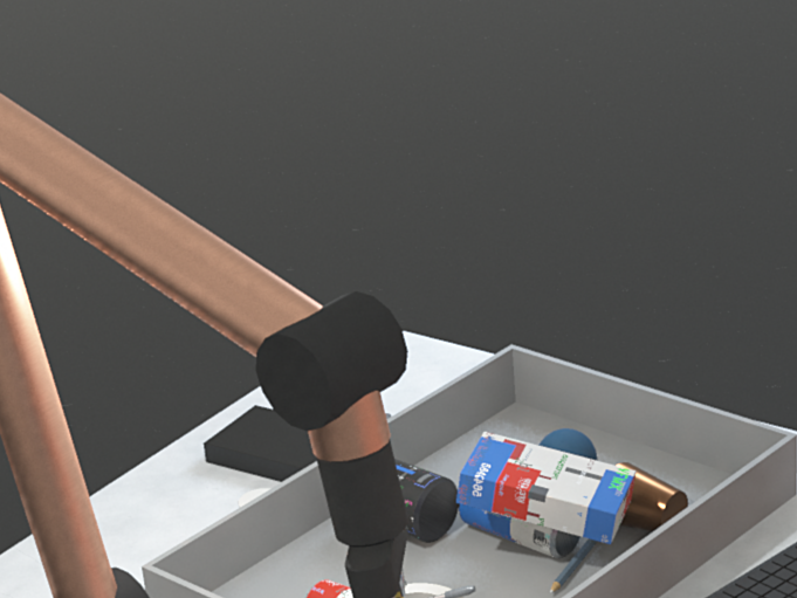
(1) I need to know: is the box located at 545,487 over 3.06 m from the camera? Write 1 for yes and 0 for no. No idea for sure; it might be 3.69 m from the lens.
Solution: 0
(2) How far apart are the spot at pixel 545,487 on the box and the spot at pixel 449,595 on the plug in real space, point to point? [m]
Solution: 0.15
